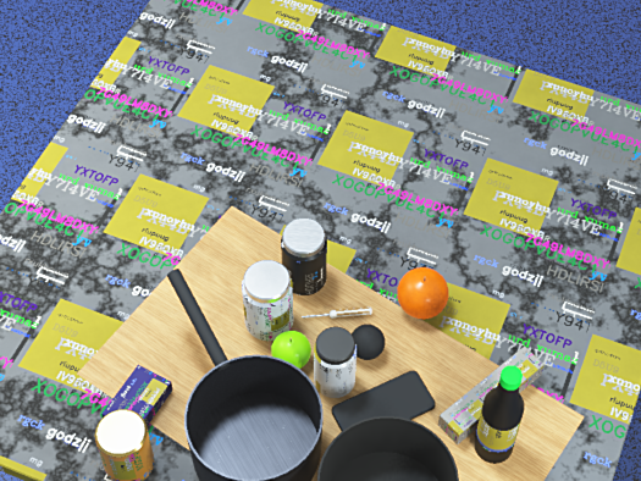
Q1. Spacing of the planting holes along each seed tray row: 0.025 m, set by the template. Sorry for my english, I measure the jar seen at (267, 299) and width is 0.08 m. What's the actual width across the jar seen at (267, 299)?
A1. 0.08 m

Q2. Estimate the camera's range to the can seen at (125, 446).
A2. 1.97 m

